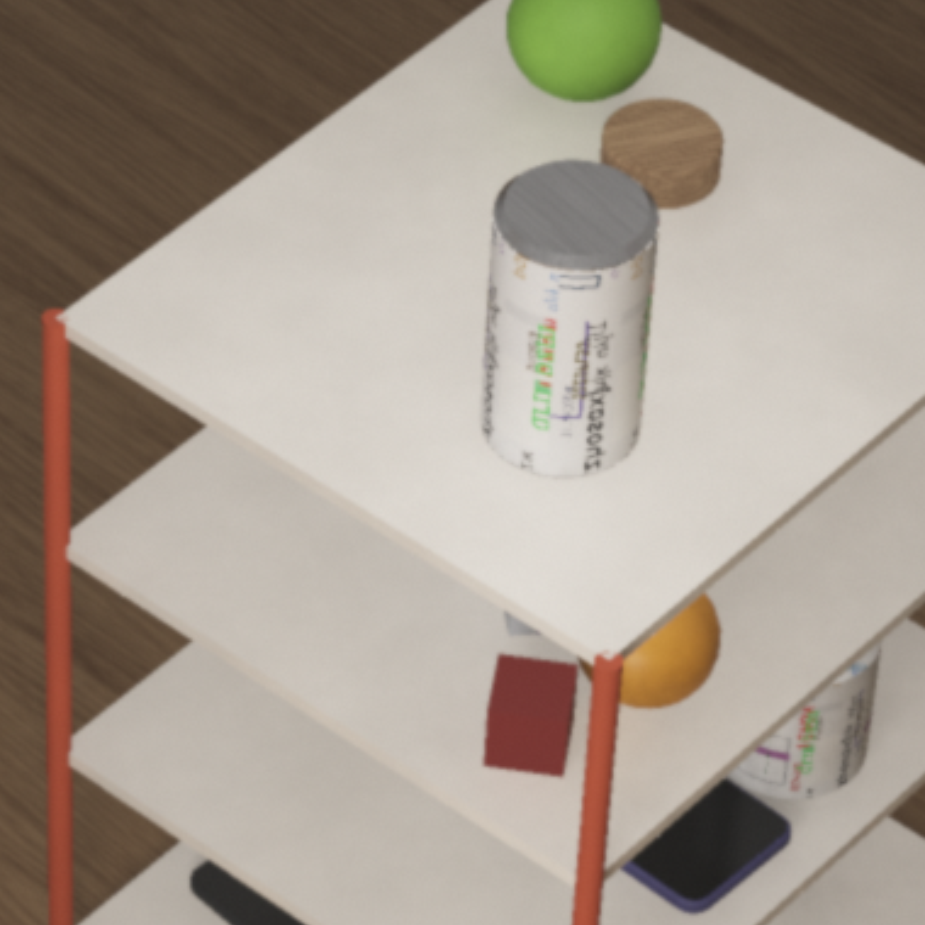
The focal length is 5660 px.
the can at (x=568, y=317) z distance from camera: 7.4 feet.
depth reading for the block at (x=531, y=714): 7.7 feet.
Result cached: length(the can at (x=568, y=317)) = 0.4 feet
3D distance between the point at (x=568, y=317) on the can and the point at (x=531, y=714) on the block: 0.6 feet.
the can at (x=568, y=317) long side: 0.4 feet.
